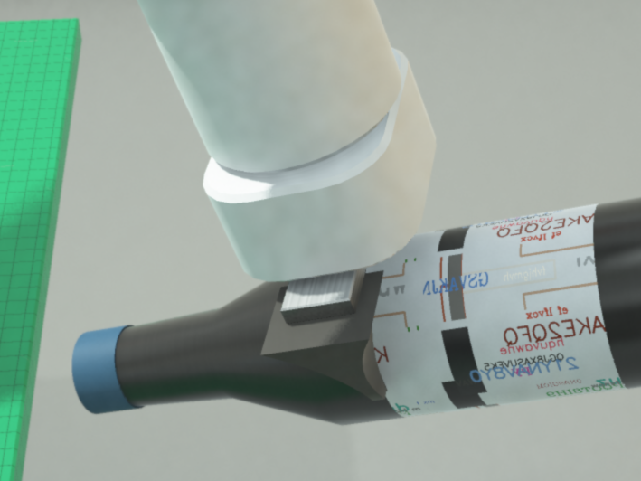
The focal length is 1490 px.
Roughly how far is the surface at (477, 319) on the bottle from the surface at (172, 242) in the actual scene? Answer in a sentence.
That's roughly 78 inches.

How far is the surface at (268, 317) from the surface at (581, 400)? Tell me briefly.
roughly 66.7 inches

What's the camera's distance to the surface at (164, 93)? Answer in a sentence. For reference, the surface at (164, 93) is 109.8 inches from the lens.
The answer is 109.8 inches.

